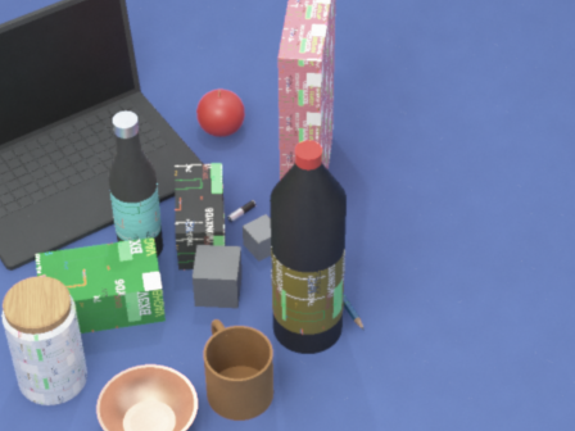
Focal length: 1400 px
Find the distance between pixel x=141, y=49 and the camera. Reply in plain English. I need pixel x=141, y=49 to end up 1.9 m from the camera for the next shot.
2.14 m.

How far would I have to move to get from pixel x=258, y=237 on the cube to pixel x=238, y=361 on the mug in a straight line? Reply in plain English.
It comes to 0.19 m.

